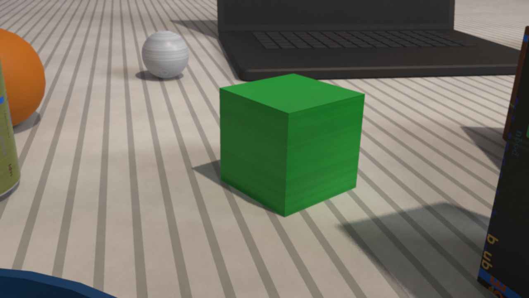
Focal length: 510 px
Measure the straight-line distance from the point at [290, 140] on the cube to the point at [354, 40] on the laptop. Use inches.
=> 17
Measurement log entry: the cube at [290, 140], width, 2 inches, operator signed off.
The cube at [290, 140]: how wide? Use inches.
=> 2
